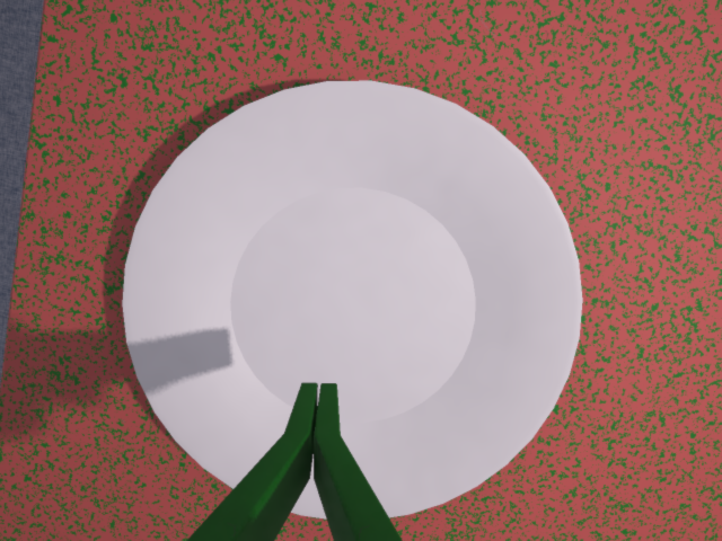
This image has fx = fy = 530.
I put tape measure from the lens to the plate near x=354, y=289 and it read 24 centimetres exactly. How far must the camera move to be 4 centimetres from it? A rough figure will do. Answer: 20 centimetres
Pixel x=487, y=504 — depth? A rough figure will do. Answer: roughly 27 centimetres
